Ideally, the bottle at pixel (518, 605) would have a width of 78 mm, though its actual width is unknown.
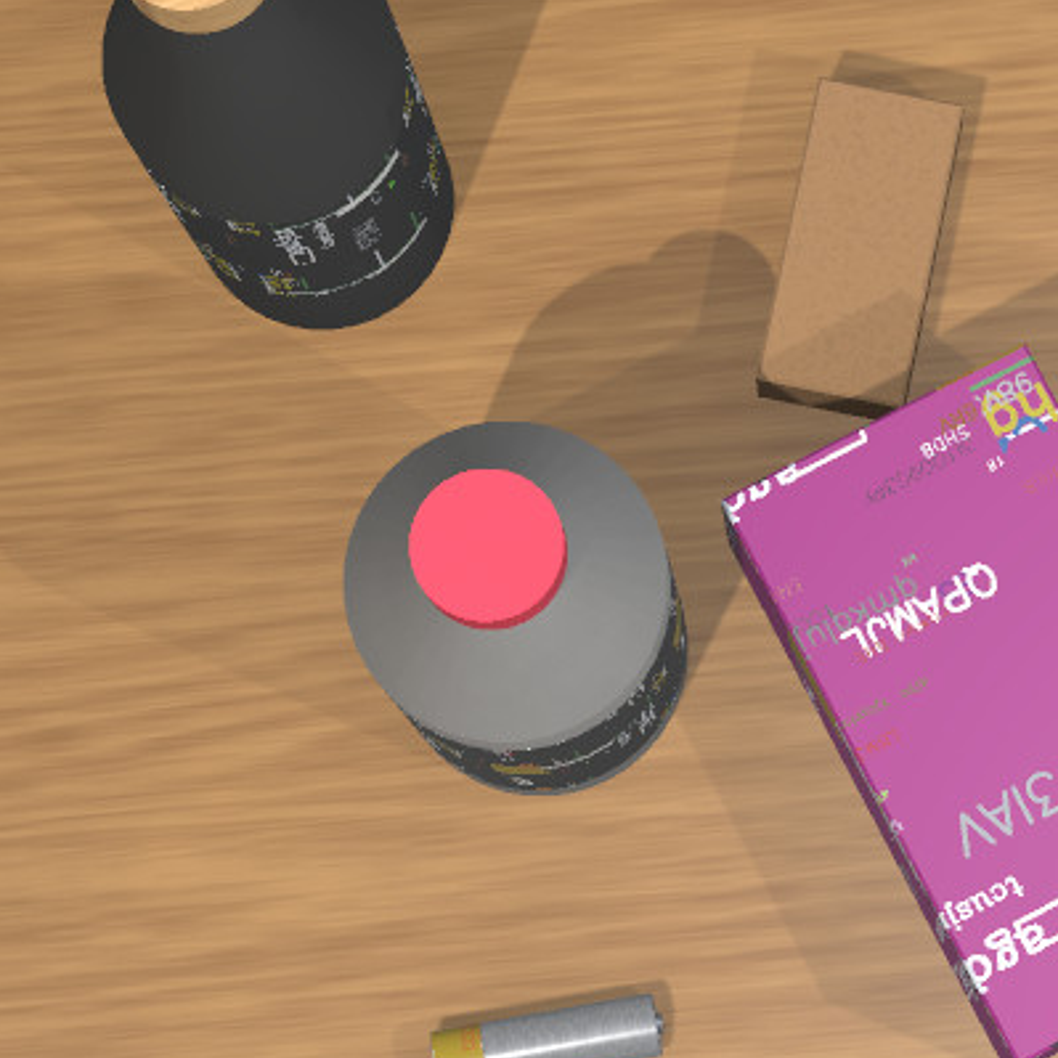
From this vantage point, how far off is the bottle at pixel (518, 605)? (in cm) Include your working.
Physical span ≈ 6.5 cm
Edges: (363, 661), (668, 559)
Span in pixels = √((668 − 363)² + (661 − 559)²) = 322 px
Focal length ≈ 4900 px
Depth = focal length × physical span / span in pixels = 4900 × 6.5 / 322 = 98.9 cm
